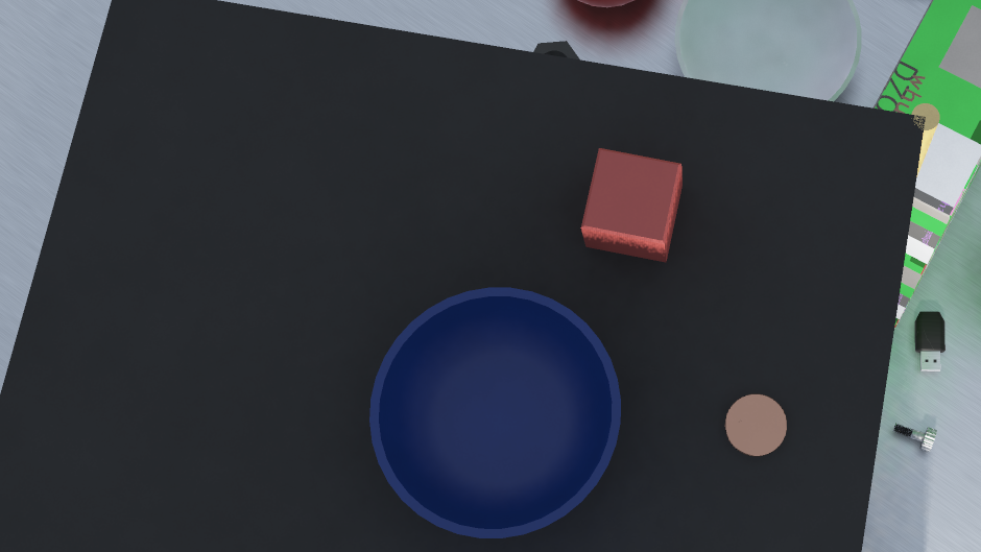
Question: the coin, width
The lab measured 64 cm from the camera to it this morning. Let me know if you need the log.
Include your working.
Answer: Depth = 64.0 cm (as stated)
Endpoints: (725, 425), (786, 425)
Span in pixels = 786 - 725 = 61 px
Focal length: about 1880 px
Physical span = depth * span in pixels / focal length = 64.0 * 61 / 1880 = 2.1 cm
